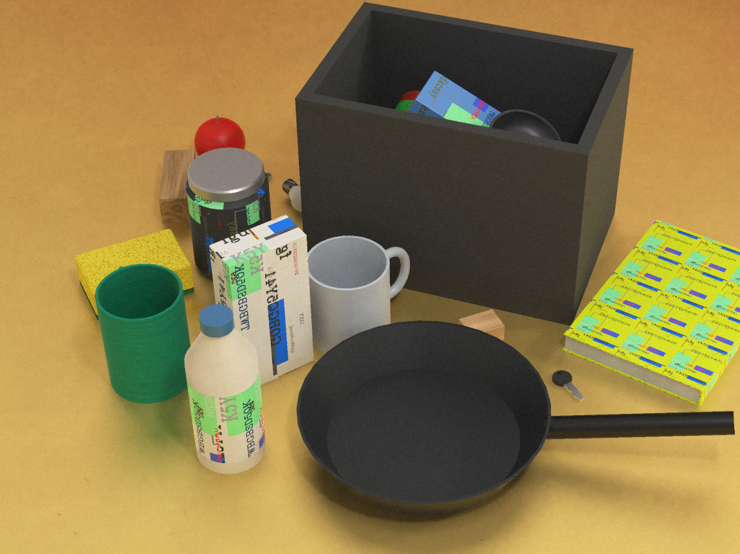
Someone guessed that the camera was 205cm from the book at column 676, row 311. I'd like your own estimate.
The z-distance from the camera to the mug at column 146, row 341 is 140cm.
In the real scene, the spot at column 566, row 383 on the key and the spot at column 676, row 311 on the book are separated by 15cm, point to point.
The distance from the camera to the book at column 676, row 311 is 151cm.
